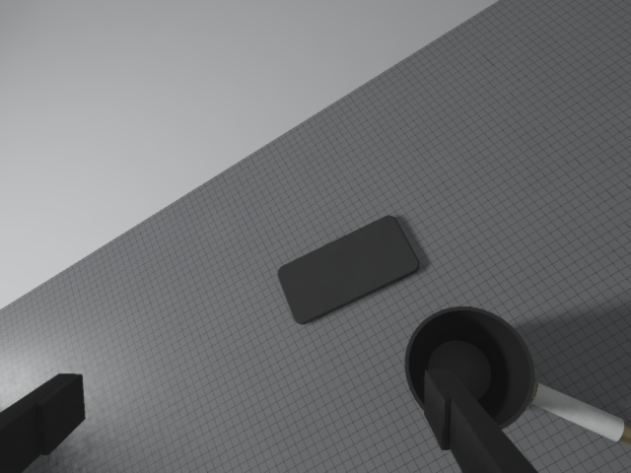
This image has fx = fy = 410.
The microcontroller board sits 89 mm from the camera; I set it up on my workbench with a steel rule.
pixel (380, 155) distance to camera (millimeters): 486
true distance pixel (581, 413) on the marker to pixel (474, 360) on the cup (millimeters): 89
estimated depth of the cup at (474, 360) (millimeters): 387
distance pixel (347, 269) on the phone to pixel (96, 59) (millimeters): 2039
